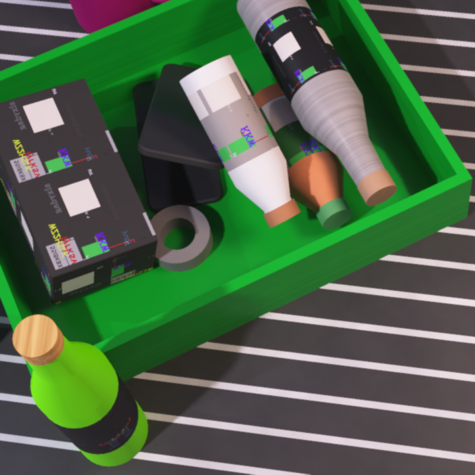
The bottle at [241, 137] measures 0.048 meters across.
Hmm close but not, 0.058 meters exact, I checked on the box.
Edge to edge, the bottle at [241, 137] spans 0.058 meters.
